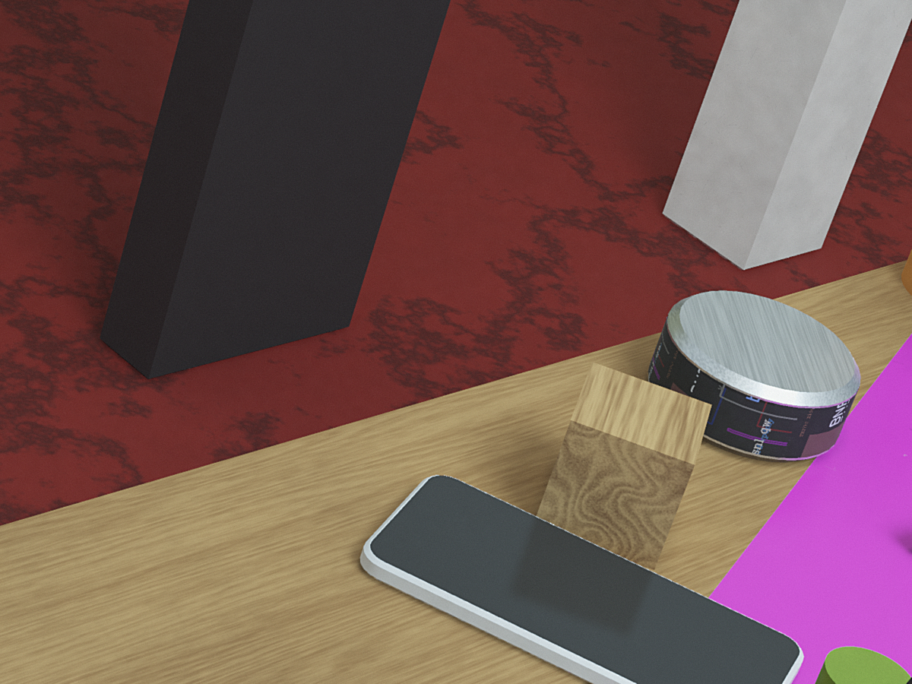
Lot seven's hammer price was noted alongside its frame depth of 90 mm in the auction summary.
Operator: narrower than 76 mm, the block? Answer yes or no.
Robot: yes
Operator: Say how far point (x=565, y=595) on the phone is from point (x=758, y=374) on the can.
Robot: 174 mm
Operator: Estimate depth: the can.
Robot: 1245 mm
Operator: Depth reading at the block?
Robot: 1145 mm
